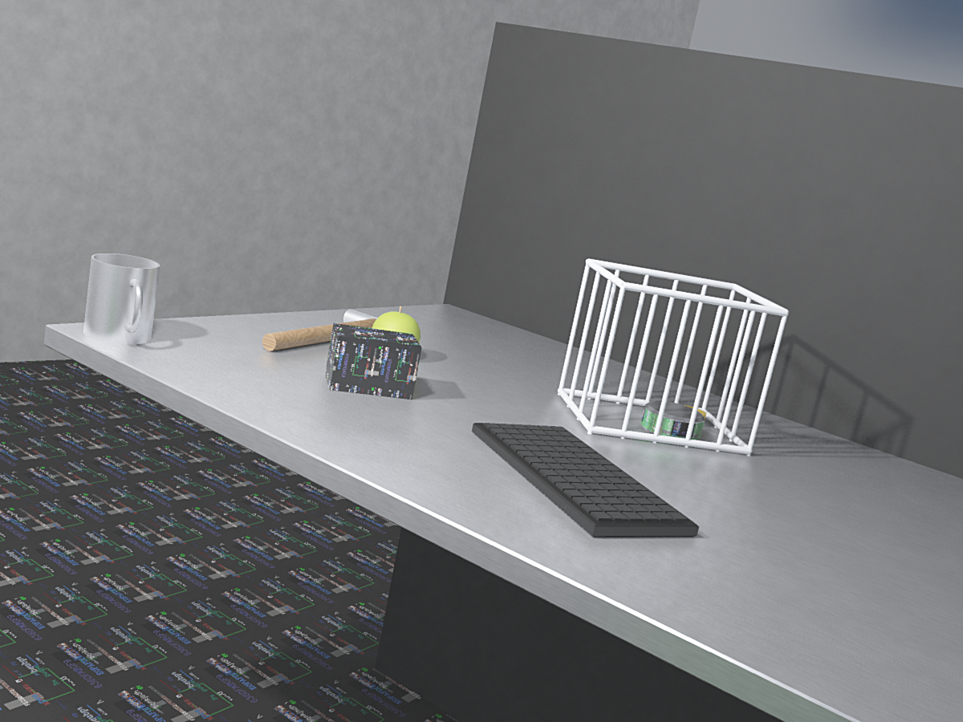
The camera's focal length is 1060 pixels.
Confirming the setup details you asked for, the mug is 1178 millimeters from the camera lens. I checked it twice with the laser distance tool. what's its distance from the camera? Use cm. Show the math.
Distance ≈ 117.8 cm (given)
There's nothing to calculate: the depth is 117.8 cm.
